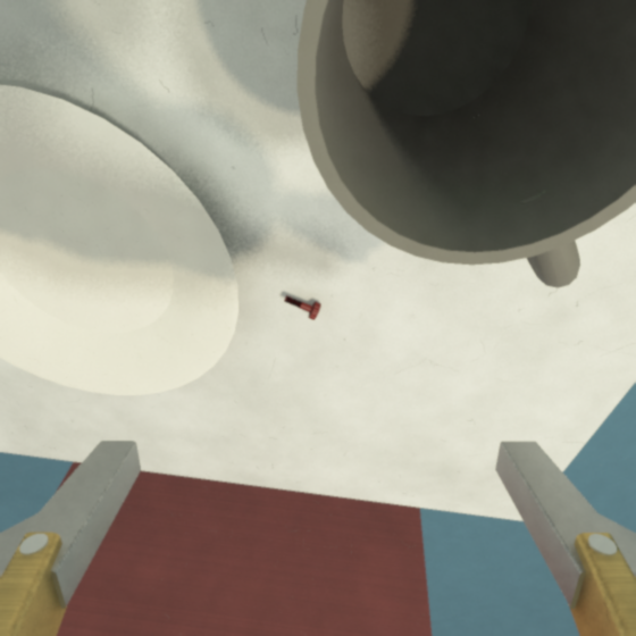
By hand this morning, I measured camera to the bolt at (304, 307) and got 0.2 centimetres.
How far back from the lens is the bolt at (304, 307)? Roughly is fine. About 23 centimetres, going by the photo. Is 0.2 centimetres a typo?
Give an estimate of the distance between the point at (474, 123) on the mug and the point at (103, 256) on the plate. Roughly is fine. 18 centimetres
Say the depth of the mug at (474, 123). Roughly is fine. 15 centimetres
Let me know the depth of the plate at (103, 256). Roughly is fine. 22 centimetres
